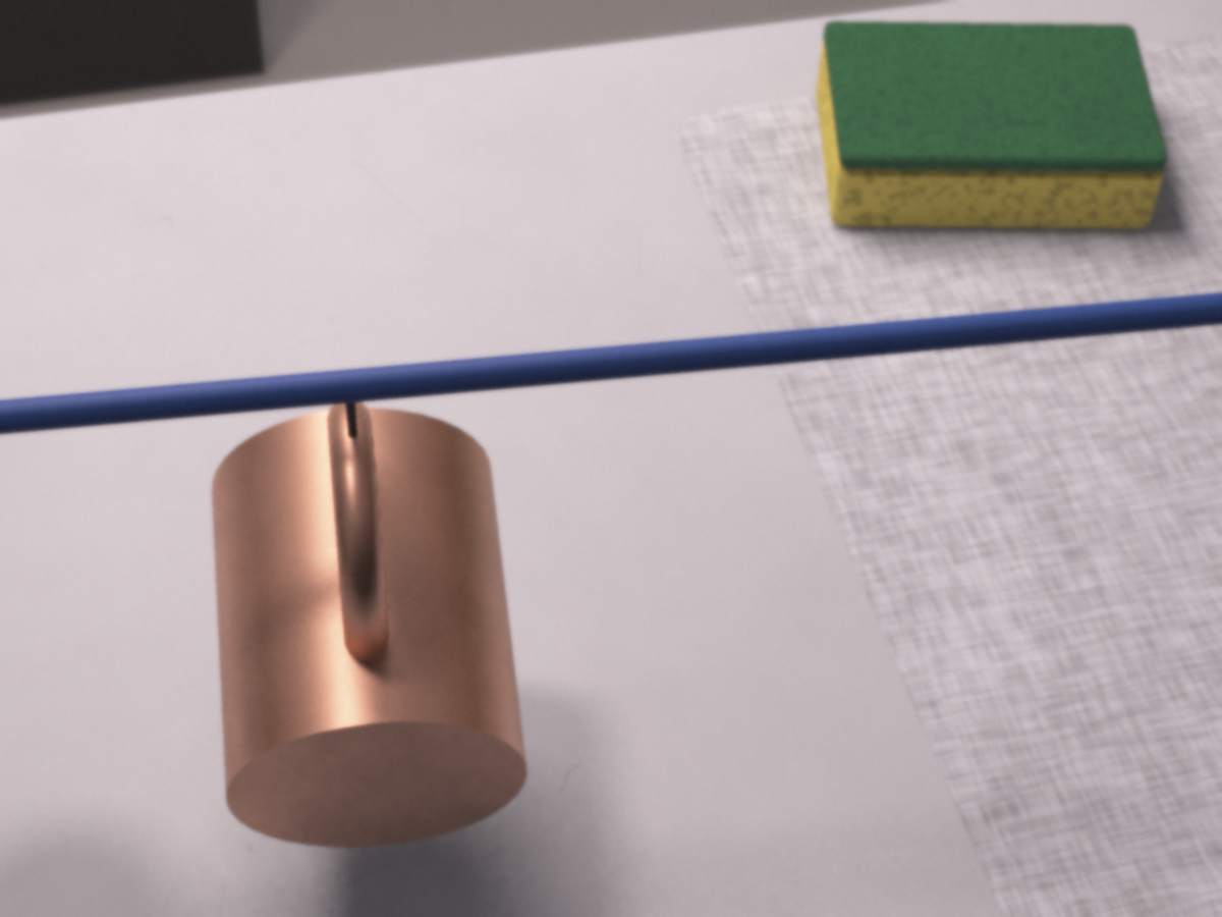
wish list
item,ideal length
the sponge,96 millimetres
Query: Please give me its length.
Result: 110 millimetres
